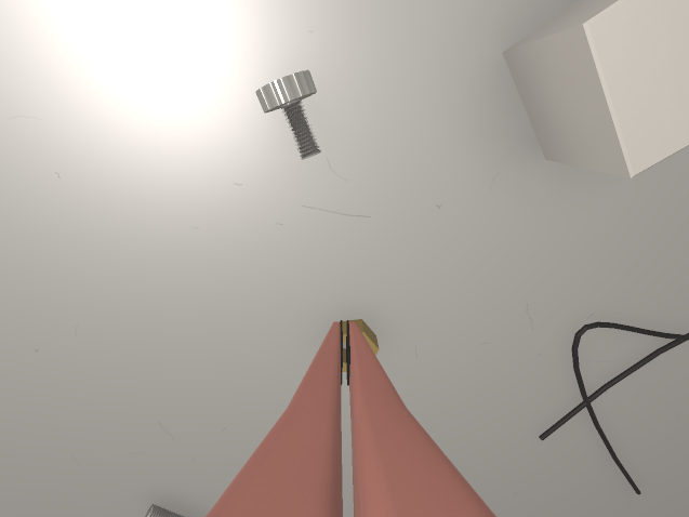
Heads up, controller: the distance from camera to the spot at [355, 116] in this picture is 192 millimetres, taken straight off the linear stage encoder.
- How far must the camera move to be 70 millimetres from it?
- 122 millimetres.
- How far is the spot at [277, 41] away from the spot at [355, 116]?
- 53 millimetres.
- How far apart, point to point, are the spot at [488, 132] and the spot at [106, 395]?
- 319 millimetres.
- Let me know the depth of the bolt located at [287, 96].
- 162 millimetres.
